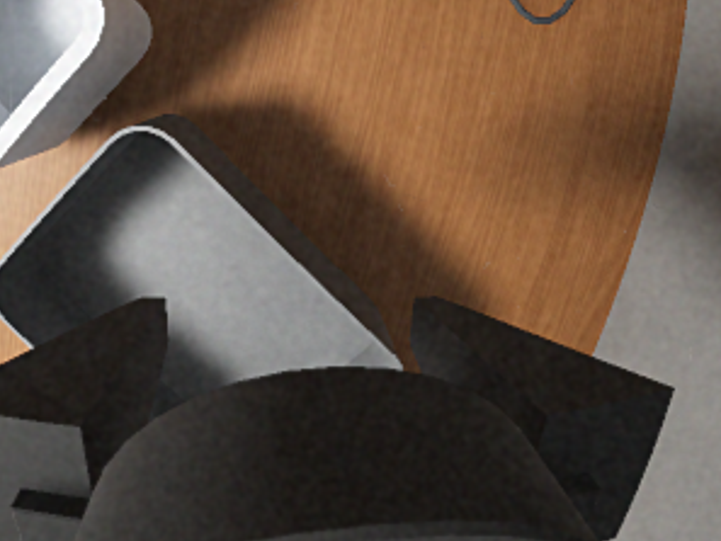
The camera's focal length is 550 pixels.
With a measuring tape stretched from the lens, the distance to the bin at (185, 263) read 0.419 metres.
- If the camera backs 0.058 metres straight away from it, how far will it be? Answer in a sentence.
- That would be 0.477 metres.
